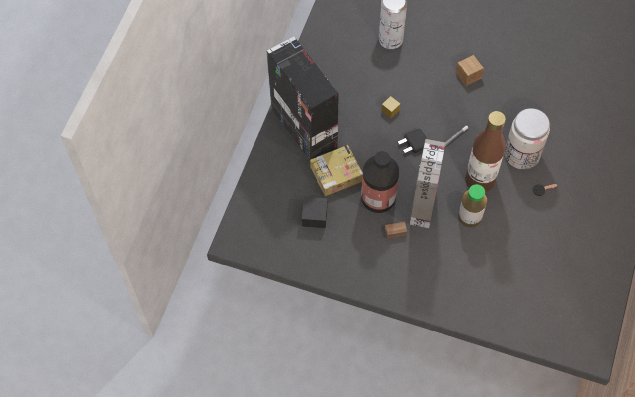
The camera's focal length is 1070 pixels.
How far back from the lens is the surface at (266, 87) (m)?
2.97 m
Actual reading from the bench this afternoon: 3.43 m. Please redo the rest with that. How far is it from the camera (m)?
3.43 m
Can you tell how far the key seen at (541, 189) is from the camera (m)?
2.44 m
